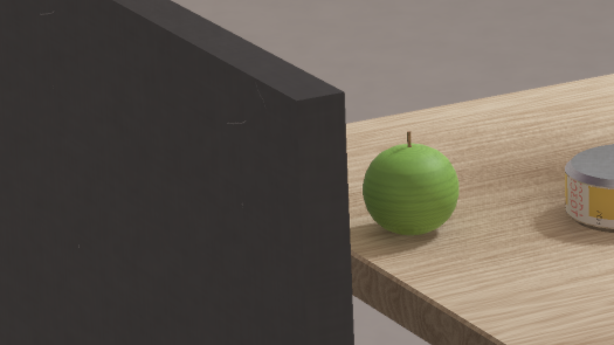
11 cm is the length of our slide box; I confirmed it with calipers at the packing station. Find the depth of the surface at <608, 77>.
Seen from the camera, the surface at <608, 77> lies at a depth of 253 cm.
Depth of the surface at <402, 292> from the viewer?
Along the camera's viewing axis, the surface at <402, 292> is 214 cm out.
